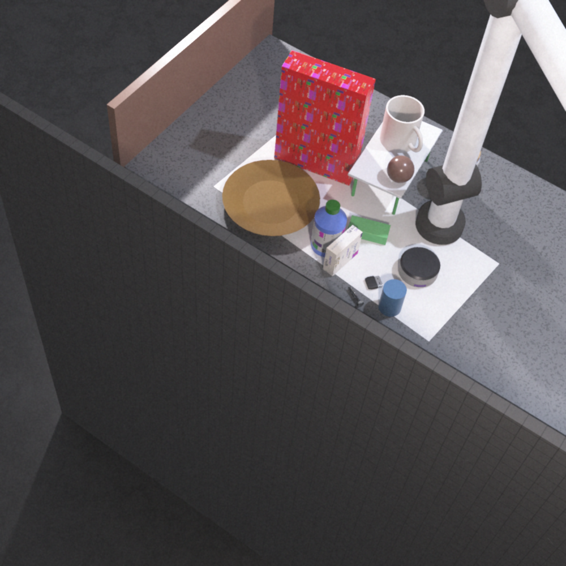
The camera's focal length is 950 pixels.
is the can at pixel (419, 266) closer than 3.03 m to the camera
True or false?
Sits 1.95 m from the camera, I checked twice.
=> true
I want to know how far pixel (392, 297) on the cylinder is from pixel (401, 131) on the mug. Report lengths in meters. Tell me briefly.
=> The distance from pixel (392, 297) on the cylinder to pixel (401, 131) on the mug is 0.37 m.
